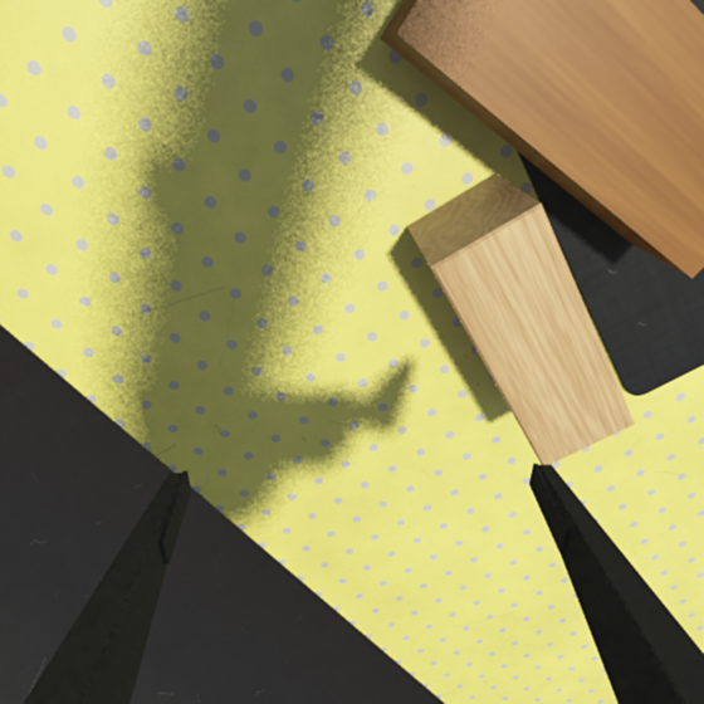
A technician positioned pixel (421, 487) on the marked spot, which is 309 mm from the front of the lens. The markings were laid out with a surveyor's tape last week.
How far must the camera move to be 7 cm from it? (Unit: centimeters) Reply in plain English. That comes to 23.9 cm.
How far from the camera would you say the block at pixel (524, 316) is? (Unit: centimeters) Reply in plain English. Relative to the camera, the block at pixel (524, 316) sits at a depth of 20.1 cm.
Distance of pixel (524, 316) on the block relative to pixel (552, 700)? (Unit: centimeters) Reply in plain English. The Euclidean distance from pixel (524, 316) on the block to pixel (552, 700) measures 36.7 cm.
